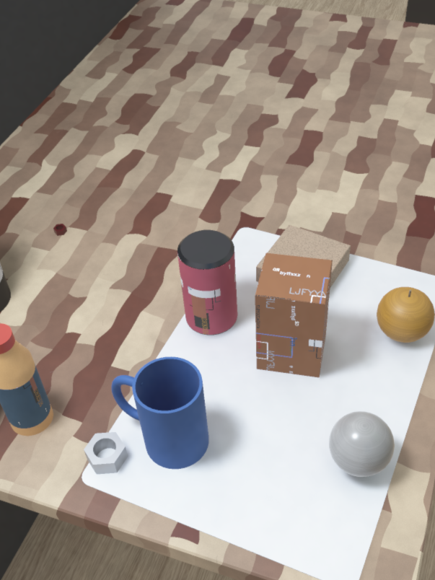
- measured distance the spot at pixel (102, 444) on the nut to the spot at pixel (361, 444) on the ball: 0.279 m
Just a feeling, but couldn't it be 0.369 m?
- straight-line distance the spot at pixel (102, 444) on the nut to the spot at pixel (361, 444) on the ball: 0.279 m
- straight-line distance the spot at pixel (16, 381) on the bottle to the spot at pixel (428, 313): 0.465 m
